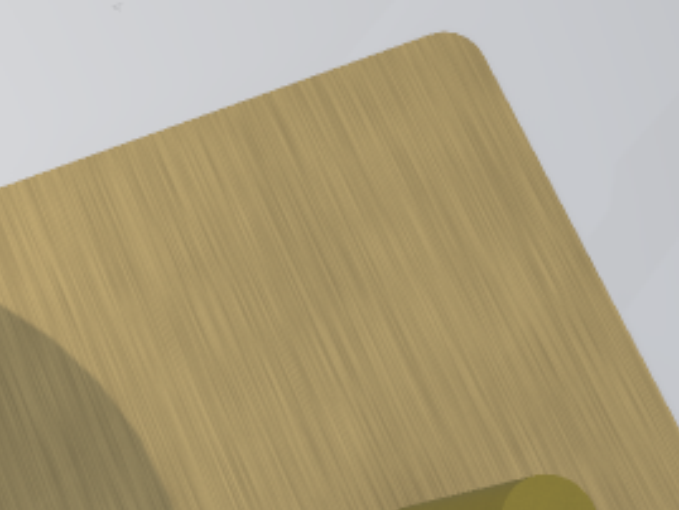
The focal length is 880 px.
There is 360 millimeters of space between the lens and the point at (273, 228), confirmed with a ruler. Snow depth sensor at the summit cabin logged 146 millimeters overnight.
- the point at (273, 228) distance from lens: 360 millimeters
